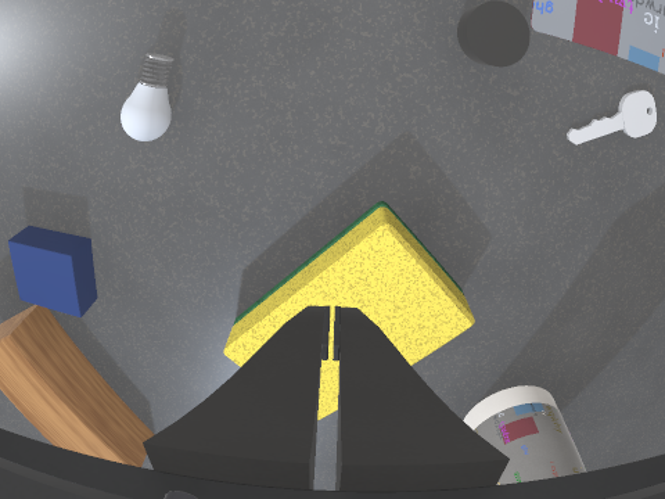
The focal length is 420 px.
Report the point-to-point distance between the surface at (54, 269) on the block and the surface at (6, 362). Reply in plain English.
Roughly 79 mm in a straight line.
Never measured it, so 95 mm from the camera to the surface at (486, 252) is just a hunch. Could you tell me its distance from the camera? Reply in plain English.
Its depth is about 190 mm.
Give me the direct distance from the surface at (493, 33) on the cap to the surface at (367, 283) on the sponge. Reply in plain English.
About 109 mm.
